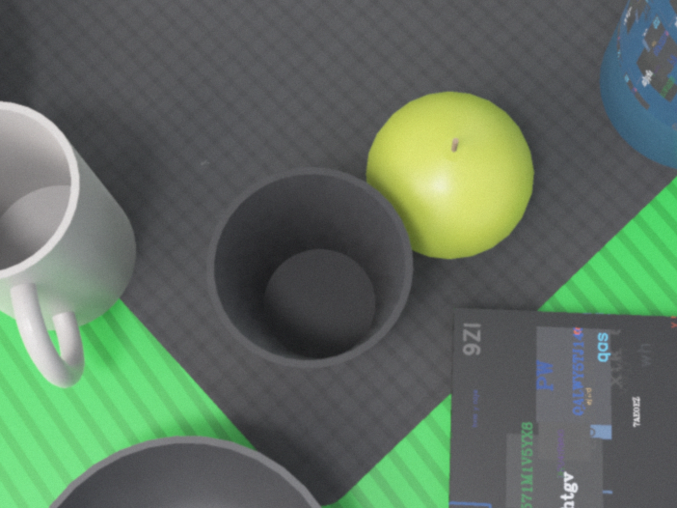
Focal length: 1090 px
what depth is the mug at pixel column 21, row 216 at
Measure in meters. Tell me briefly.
About 0.513 m.

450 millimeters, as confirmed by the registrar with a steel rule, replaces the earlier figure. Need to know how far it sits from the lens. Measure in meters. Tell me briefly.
That's given as 0.45 m.

